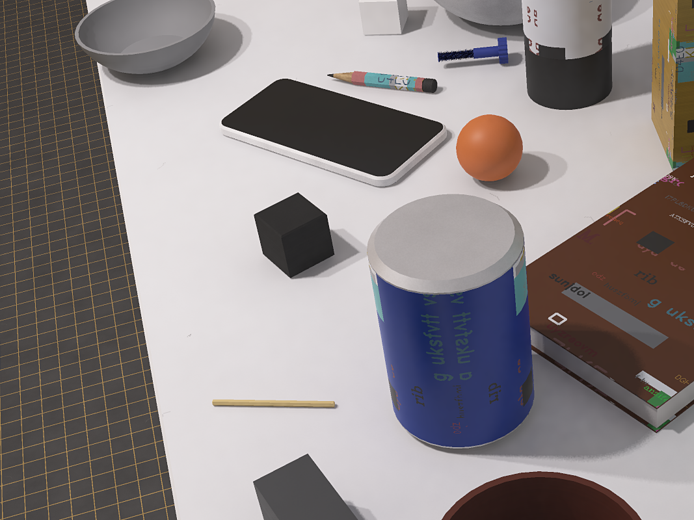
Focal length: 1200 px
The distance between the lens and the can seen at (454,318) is 54.5 cm.
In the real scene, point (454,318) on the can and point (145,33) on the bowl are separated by 55.4 cm, point to point.
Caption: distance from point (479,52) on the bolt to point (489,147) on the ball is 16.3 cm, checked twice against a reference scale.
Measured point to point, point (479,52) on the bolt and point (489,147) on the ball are 16.3 cm apart.
